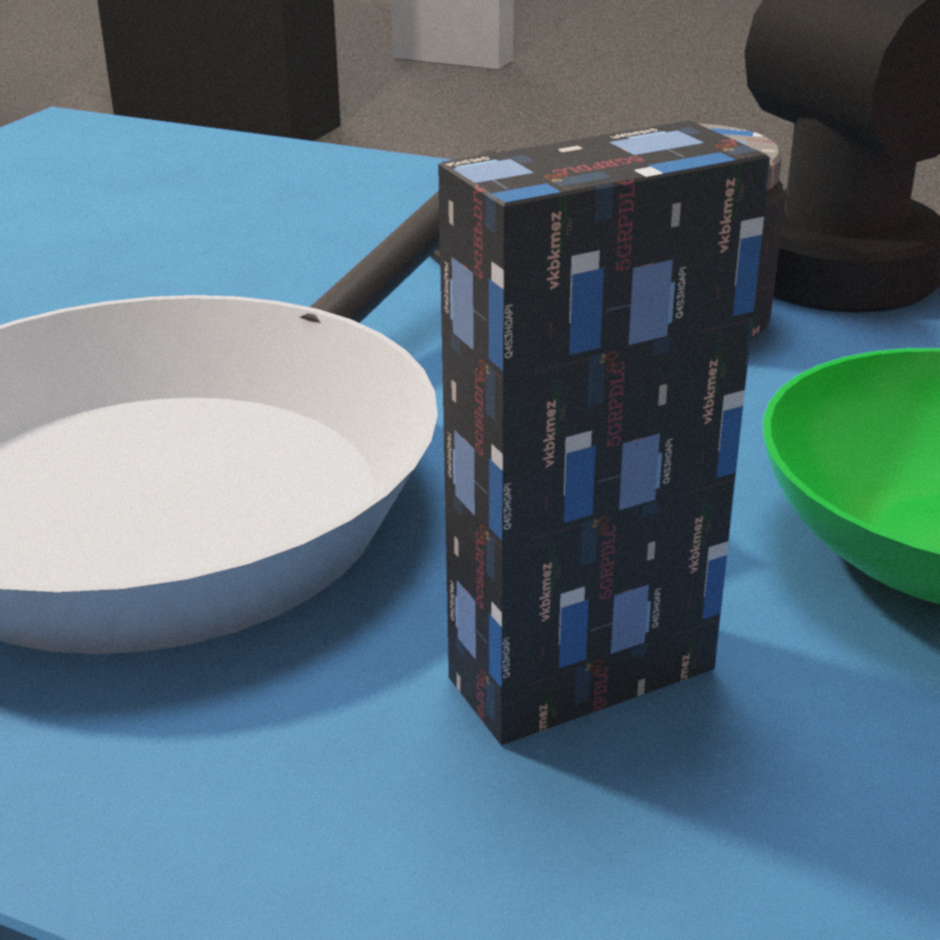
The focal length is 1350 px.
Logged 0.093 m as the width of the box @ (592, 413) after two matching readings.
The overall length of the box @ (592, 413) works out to 0.188 m.
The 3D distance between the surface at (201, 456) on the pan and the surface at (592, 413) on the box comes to 0.257 m.
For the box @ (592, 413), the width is 0.093 m.
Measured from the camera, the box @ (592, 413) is 0.395 m away.
